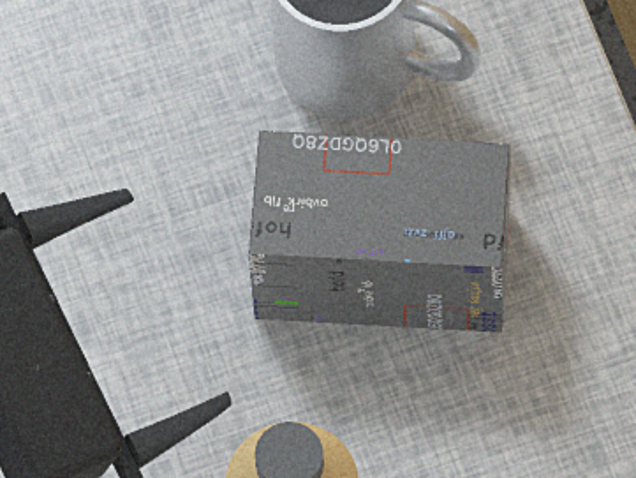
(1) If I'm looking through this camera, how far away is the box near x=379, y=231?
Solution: 2.82 metres
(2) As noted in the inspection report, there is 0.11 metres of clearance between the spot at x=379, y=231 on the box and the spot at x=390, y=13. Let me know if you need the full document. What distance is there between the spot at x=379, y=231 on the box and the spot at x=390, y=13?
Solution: 0.11 metres
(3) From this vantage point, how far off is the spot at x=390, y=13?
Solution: 3.05 metres
